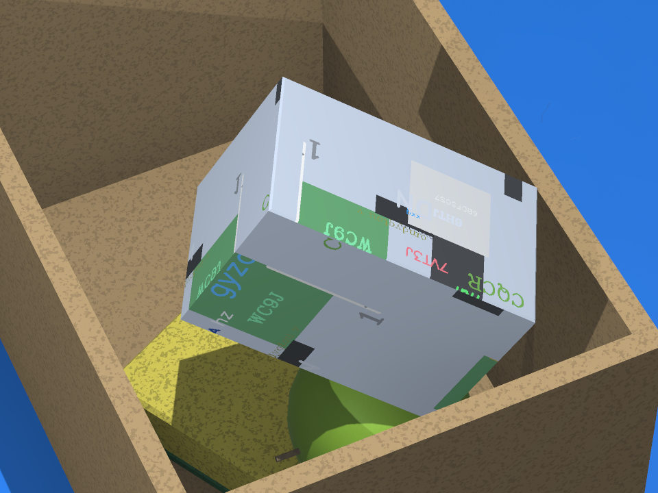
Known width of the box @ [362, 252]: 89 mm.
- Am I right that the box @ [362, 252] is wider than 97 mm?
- nope
